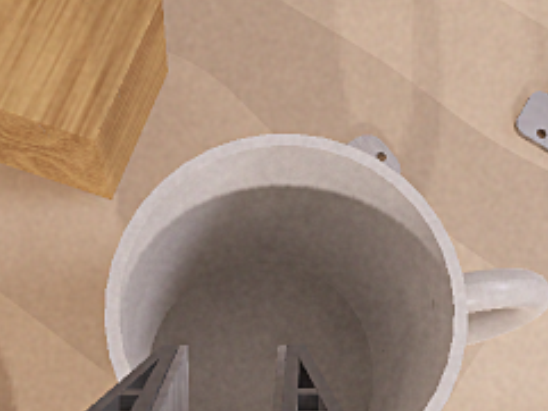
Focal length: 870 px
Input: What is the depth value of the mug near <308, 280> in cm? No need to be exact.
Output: 30
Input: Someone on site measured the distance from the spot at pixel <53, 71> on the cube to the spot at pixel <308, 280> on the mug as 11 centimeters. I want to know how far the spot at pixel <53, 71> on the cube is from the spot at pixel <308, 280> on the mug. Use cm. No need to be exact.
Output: 11
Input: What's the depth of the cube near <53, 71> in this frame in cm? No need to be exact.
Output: 27
